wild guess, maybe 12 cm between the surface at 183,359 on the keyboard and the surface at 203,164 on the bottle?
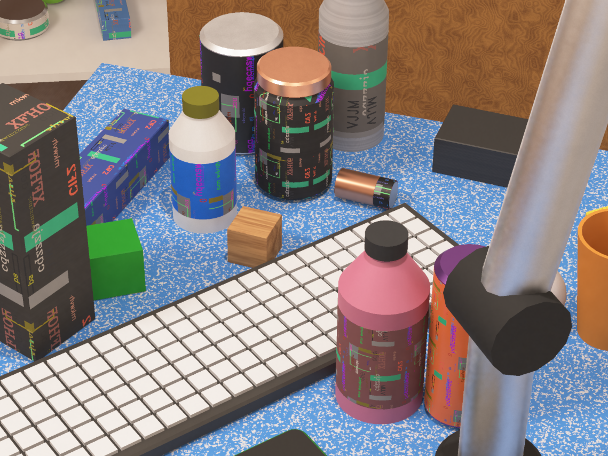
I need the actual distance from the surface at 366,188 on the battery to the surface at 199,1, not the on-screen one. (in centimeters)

Approx. 45.6 cm.

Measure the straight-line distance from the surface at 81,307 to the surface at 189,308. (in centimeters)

Approx. 8.4 cm.

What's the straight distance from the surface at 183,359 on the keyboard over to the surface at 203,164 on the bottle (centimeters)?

Approx. 18.6 cm.

